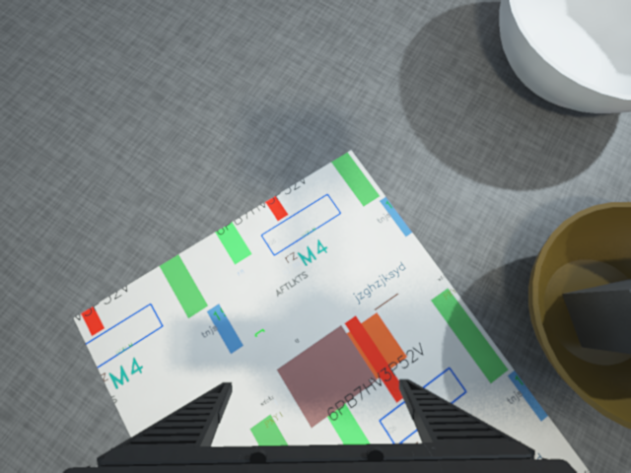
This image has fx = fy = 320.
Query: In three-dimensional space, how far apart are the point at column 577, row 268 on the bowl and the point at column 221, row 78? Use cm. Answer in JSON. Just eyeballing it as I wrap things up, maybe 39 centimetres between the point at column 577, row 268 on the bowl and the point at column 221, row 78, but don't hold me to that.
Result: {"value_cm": 27.9}
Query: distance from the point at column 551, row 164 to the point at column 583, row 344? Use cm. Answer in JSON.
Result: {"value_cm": 12.2}
